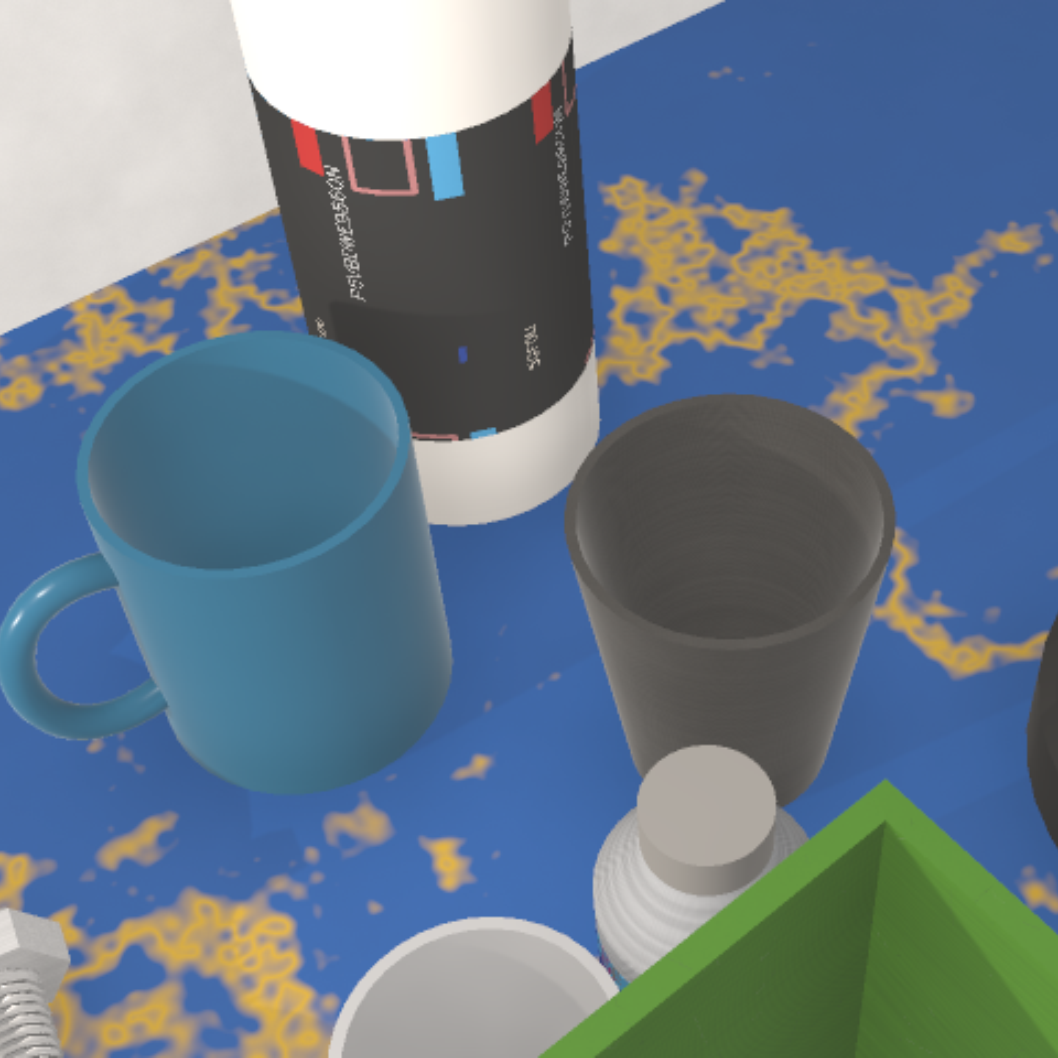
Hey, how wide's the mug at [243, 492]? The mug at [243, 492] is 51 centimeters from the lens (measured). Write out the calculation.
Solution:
Depth ≈ 51.0 cm (as stated)
Endpoints: (82, 508), (444, 607)
Size in the image = √((444 - 82)² + (607 - 508)²) = 375 px
Focal length ≈ 1910 px
Physical size = depth · size in the image / focal length = 51.0 · 375 / 1910 = 10.0 cm
